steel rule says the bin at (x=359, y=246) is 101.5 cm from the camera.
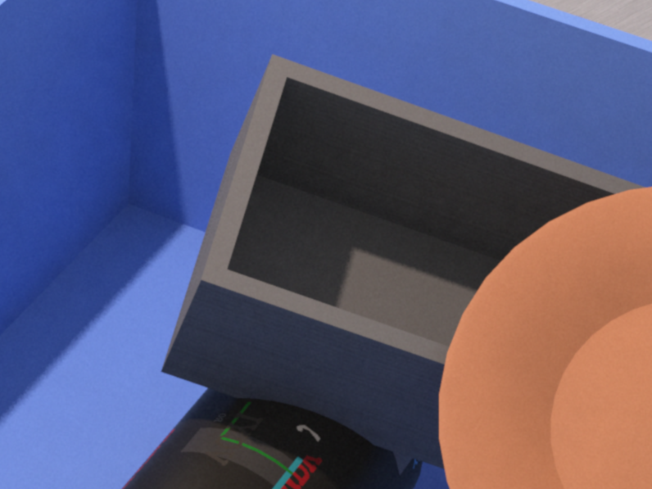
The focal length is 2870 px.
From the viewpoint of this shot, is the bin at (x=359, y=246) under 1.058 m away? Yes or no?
yes
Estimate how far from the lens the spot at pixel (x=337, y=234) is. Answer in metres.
1.015 m
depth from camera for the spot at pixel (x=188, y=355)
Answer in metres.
0.959 m
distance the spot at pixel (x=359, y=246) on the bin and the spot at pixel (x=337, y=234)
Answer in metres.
0.009 m
